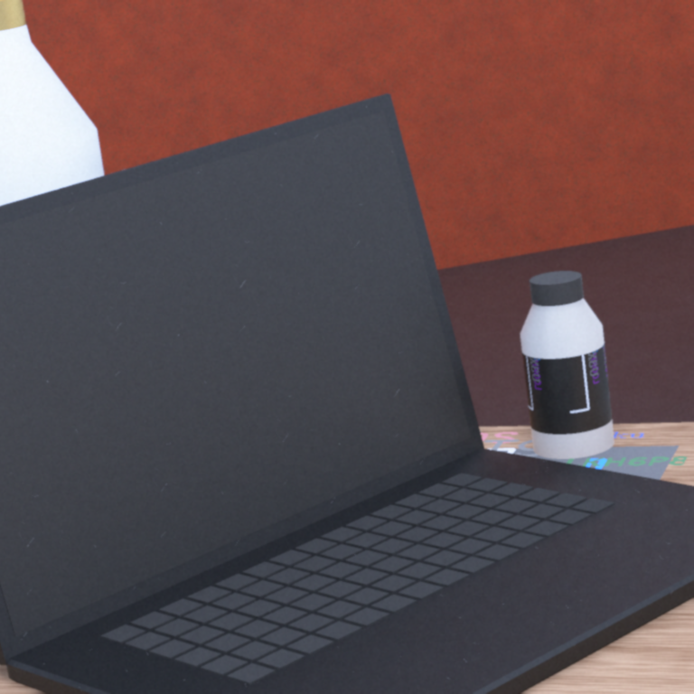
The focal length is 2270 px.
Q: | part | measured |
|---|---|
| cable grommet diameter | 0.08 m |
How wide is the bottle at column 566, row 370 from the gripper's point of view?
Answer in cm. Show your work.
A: Depth ≈ 131.8 cm
Opposite edges: (525, 369), (605, 360)
Size in pixels = √((605 − 525)² + (369 − 360)²) = 81 px
Physical size = depth × size in pixels / focal length = 131.8 × 81 / 2270 = 4.7 cm
